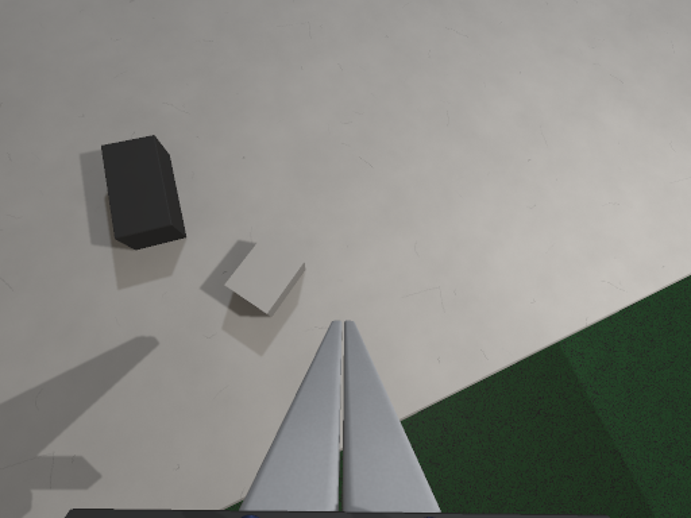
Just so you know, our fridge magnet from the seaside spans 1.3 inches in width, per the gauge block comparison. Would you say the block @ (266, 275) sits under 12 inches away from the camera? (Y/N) Y
